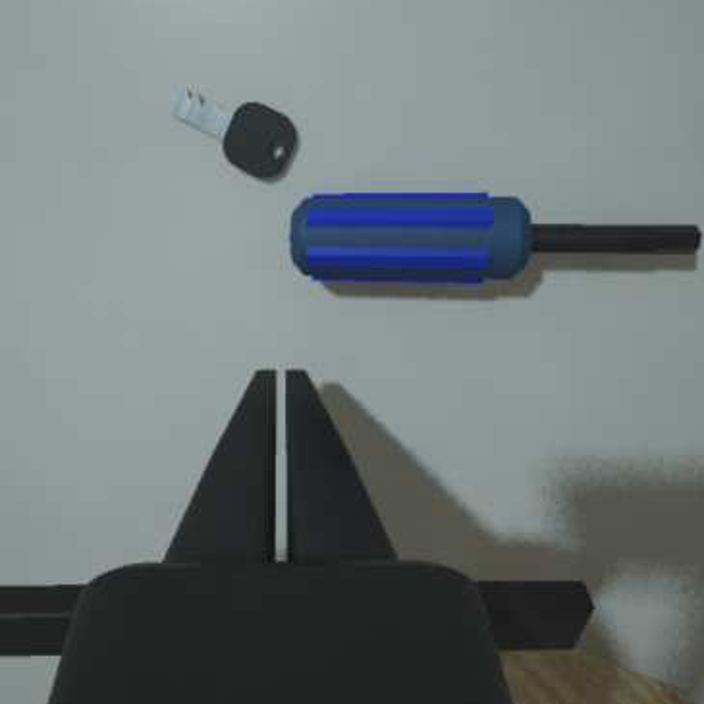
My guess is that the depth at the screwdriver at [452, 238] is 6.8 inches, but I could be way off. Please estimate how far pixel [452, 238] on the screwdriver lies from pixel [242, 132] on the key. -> Measured point to point, pixel [452, 238] on the screwdriver and pixel [242, 132] on the key are 2.6 inches apart.
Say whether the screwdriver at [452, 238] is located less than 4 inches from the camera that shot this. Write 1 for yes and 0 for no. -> 0
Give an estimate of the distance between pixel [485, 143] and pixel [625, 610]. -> A straight line from pixel [485, 143] to pixel [625, 610] would be 5.9 inches long.
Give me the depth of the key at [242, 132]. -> The depth of the key at [242, 132] is 6.4 inches.
